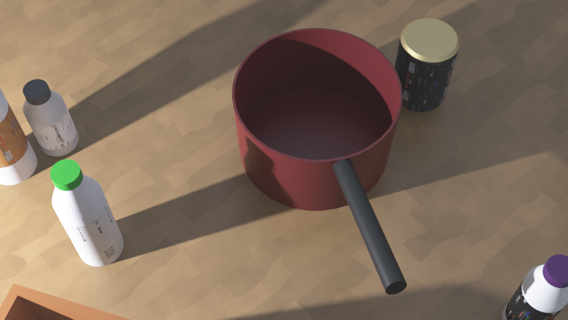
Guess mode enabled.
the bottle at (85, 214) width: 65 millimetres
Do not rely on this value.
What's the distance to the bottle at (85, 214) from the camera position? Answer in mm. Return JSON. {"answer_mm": 751}
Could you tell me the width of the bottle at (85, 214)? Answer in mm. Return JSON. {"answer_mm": 52}
